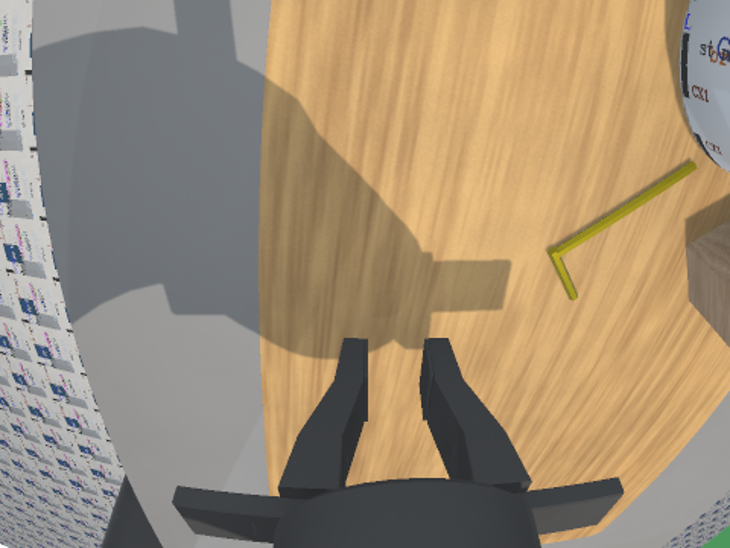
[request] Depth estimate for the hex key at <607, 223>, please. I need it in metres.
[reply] Roughly 0.135 meters.
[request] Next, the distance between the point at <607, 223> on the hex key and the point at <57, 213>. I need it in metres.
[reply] Estimated: 0.196 meters.
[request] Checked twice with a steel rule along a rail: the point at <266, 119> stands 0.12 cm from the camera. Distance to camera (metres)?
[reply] That 0.12 cm doesn't fit this picture. I'd estimate 0.118 meters.
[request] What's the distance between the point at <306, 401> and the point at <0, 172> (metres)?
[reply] approx 1.31 meters
